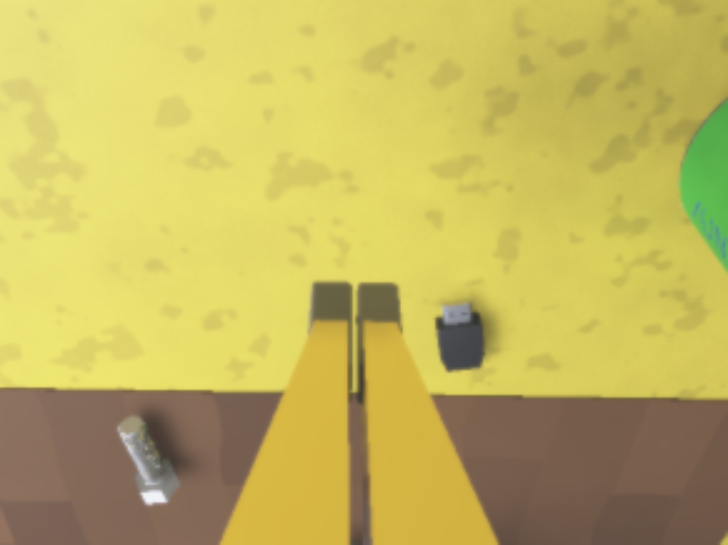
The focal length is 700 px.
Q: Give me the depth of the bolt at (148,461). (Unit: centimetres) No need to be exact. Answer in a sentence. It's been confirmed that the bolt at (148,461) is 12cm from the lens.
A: It's 12cm.
